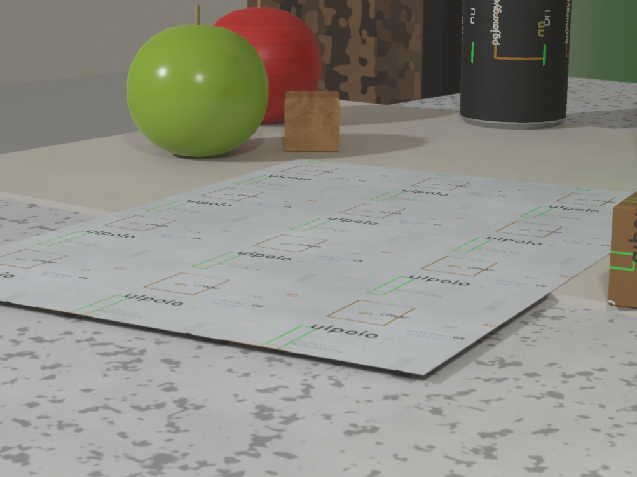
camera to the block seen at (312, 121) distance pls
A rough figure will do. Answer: around 31 in
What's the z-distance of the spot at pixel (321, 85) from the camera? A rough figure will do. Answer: around 103 in
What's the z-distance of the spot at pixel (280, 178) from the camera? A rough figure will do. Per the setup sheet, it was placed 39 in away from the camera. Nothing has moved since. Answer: 39 in
